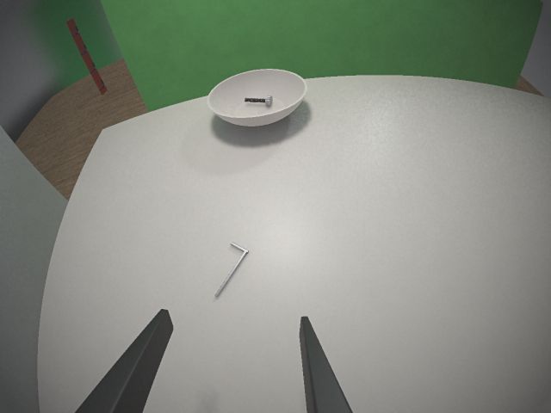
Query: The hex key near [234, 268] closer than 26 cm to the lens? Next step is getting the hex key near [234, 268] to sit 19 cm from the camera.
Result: yes
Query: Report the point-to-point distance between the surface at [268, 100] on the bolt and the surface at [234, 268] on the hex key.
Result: around 21.4 cm
